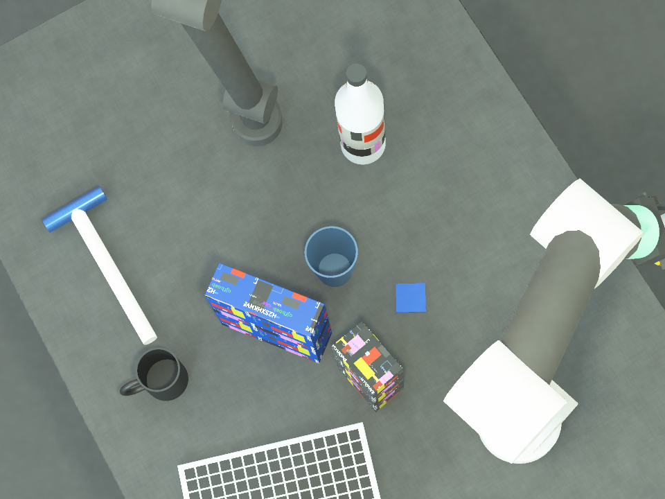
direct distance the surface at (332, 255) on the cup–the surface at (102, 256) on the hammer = 0.38 m
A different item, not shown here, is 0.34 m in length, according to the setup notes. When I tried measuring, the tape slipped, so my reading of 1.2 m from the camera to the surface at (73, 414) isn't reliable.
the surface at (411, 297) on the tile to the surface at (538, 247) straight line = 0.23 m
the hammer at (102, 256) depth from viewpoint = 2.29 m
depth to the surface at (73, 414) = 2.96 m
